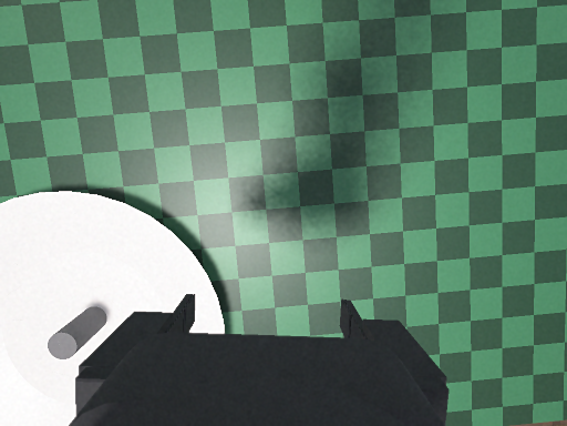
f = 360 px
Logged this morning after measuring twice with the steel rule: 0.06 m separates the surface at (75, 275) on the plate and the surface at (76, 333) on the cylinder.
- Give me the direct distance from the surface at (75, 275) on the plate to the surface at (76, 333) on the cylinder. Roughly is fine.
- I get 0.06 m.
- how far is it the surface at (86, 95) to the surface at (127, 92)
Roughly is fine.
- 0.03 m
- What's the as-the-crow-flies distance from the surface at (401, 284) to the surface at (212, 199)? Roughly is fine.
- Straight line: 0.19 m.
